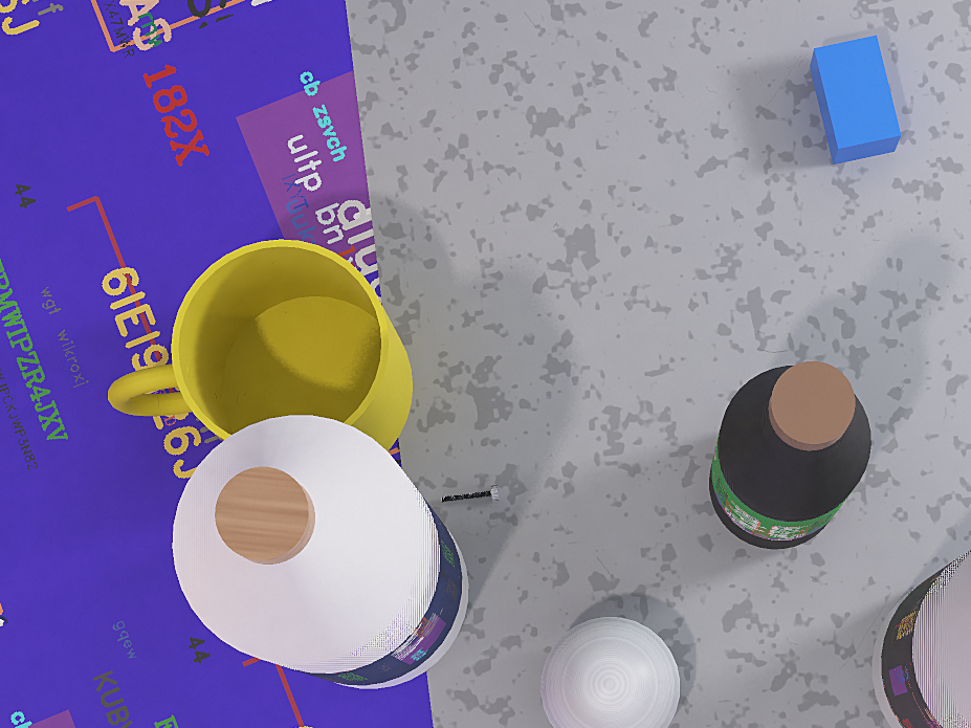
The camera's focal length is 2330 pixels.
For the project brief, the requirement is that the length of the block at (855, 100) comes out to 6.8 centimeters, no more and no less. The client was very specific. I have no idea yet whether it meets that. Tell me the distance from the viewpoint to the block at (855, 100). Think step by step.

Physical size ≈ 5.3 cm
Endpoints: (841, 42), (868, 157)
Size in pixels = √((868 - 841)² + (157 - 42)²) = 118 px
Depth = focal length · physical size / size in pixels = 2330 · 5.3 / 118 = 104.7 cm
